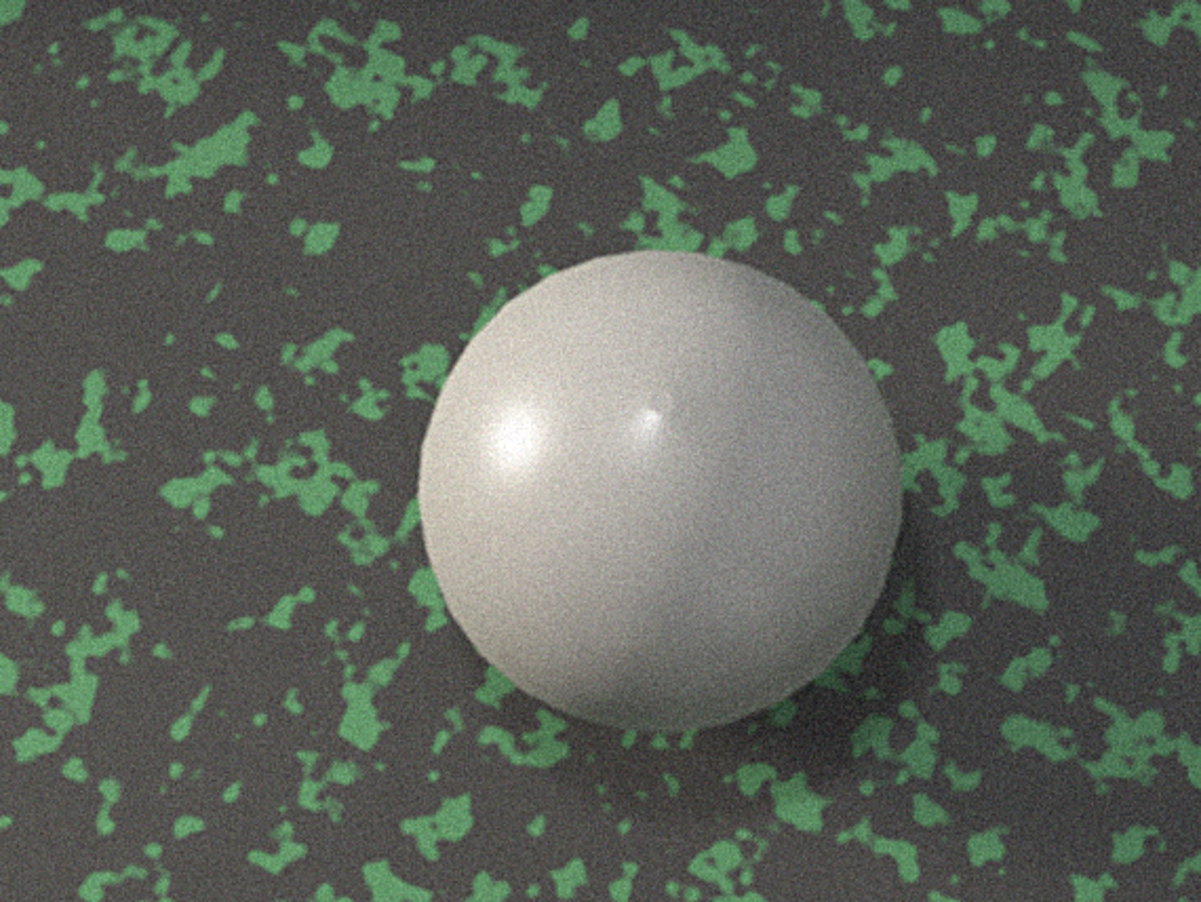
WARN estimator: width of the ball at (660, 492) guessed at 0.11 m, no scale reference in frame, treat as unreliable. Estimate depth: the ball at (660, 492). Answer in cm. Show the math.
True size ≈ 6.9 cm
Opposite edges: (430, 428), (891, 553)
Size in the image = √((891 − 430)² + (553 − 428)²) = 478 px
Focal length ≈ 2400 px
Distance = focal length × true size ÷ size in the image = 2400 × 6.9 ÷ 478 = 34.6 cm
